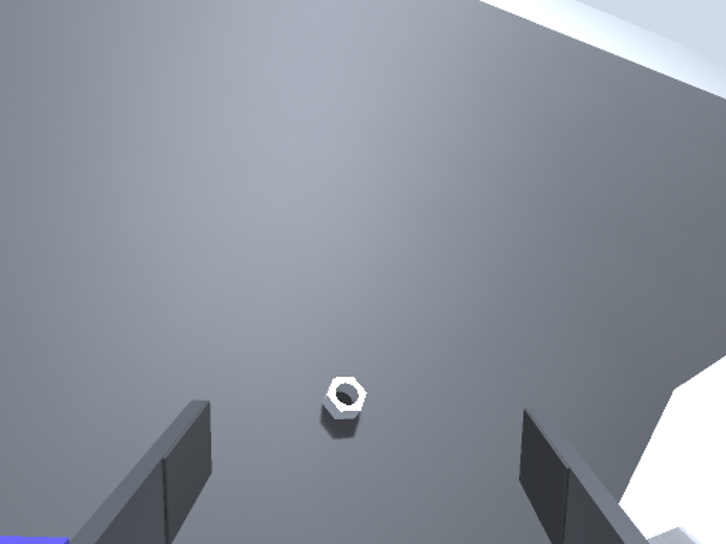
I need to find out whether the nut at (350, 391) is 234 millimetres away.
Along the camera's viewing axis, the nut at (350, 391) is 194 millimetres out.
